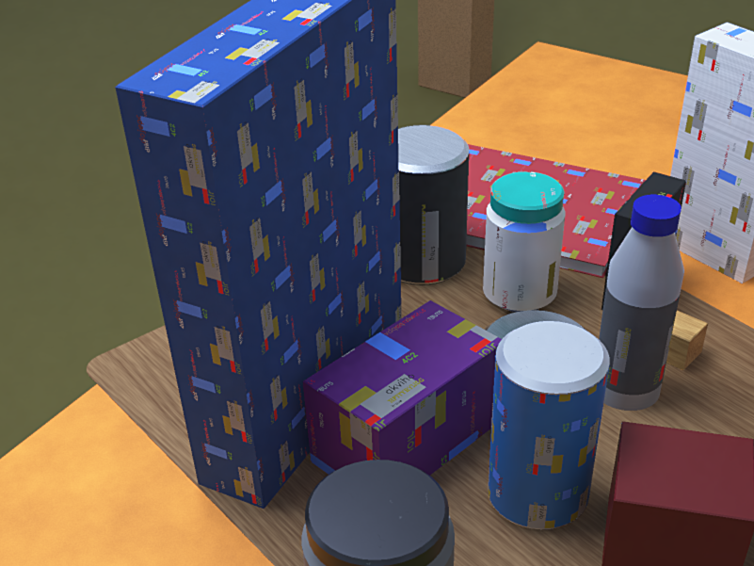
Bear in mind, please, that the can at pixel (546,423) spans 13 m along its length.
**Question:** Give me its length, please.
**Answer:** I think there's been a mix-up: it looks like 13.2 cm, not 13 m.

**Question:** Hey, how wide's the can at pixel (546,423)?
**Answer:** Around 6.3 cm across.

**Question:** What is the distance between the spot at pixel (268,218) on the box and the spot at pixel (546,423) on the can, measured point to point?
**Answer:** About 19.5 cm.

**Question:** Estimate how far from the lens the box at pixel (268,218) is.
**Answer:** It's roughly 58.1 cm from the lens.

